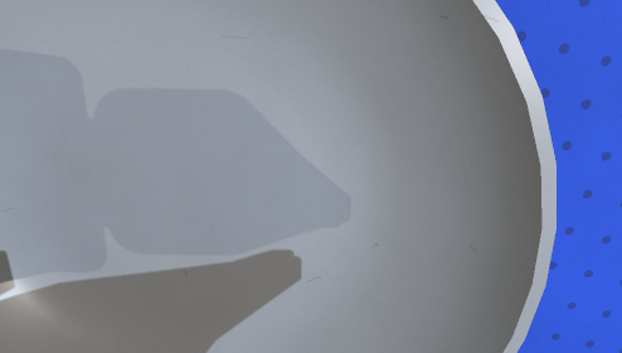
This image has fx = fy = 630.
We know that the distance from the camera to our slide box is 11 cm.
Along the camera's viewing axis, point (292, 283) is 17 cm out.
